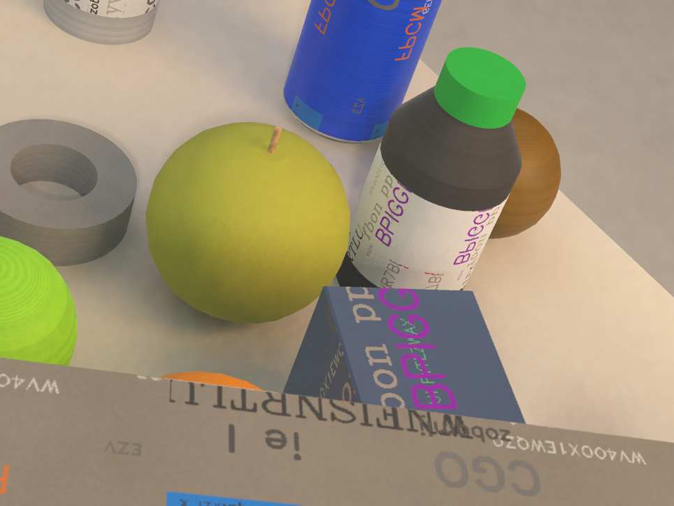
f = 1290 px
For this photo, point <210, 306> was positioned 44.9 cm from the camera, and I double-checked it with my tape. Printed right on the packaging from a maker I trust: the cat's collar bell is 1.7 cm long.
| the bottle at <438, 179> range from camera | 45.2 cm |
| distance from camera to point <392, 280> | 48.5 cm |
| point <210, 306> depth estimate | 44.9 cm |
